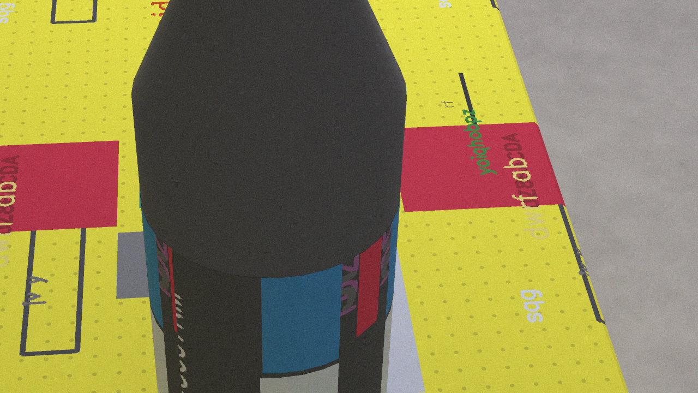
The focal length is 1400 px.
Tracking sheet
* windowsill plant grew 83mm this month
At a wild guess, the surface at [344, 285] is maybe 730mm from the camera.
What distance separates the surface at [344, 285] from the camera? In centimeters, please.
39.5 cm.
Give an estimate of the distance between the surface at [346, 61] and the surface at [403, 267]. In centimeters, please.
25.6 cm.
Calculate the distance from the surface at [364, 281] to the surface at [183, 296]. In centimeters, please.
5.2 cm.
